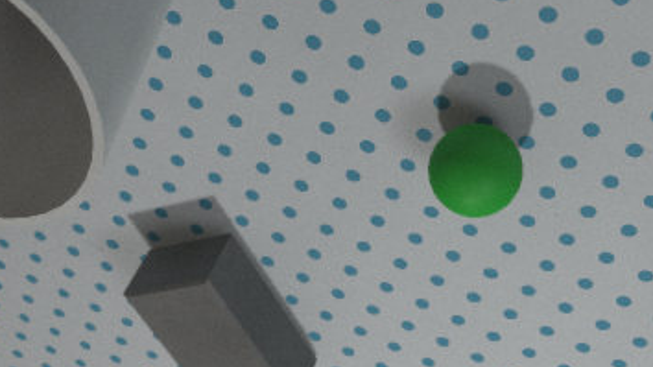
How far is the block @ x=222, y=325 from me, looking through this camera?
approximately 15.6 inches

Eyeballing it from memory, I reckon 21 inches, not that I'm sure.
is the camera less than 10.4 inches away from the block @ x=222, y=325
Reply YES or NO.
NO

